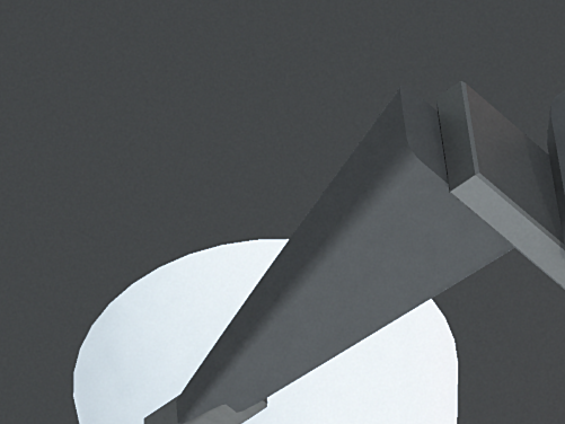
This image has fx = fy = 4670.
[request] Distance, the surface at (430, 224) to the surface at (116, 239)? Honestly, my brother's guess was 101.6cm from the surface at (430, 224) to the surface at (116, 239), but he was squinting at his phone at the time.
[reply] 134.2cm
